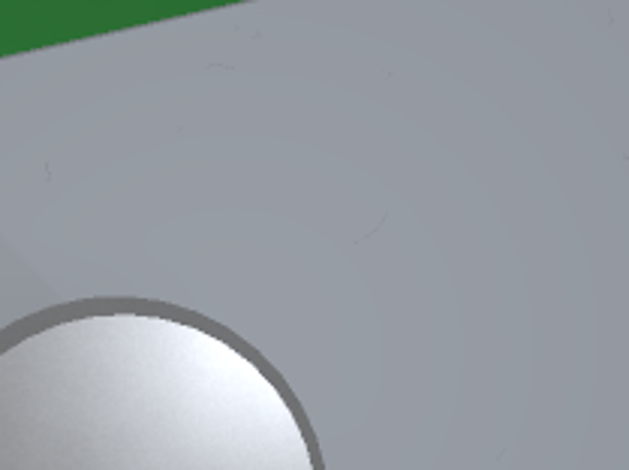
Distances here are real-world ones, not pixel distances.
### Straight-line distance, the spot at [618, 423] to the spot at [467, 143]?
115 millimeters

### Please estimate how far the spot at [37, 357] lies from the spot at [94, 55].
159 millimeters

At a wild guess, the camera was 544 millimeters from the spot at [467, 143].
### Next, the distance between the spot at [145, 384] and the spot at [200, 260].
127 millimeters

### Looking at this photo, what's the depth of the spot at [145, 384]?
124 millimeters

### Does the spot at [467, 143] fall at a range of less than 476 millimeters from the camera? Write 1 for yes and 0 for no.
1

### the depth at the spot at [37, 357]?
118 millimeters

